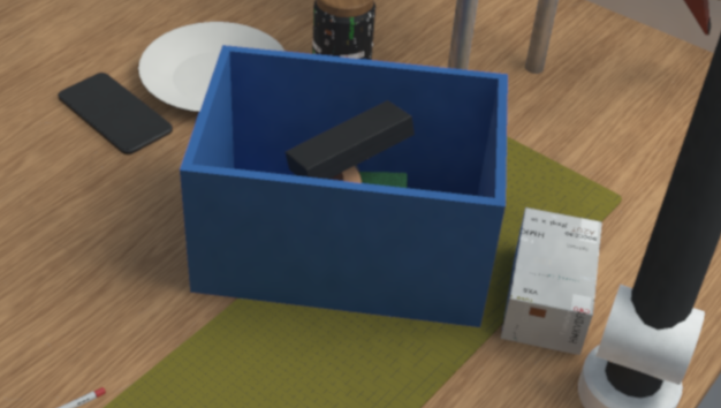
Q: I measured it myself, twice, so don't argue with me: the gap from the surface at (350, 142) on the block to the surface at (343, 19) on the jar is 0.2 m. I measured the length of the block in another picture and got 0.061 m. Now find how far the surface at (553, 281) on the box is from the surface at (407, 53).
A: 0.365 m.
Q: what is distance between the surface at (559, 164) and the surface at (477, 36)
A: 0.206 m.
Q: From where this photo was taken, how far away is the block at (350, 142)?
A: 0.809 m.
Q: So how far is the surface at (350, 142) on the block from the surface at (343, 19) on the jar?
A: 0.2 m.
